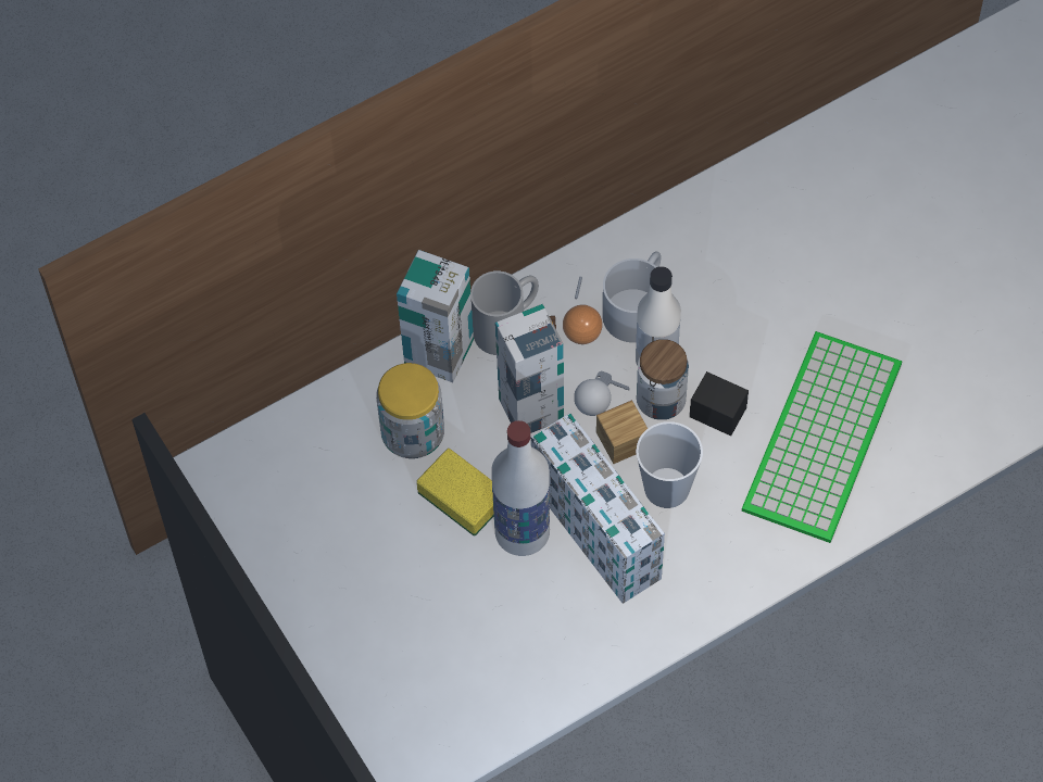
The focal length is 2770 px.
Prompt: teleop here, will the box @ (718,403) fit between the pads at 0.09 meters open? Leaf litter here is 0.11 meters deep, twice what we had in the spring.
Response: Yes.

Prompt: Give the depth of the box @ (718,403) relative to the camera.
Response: 3.84 meters.

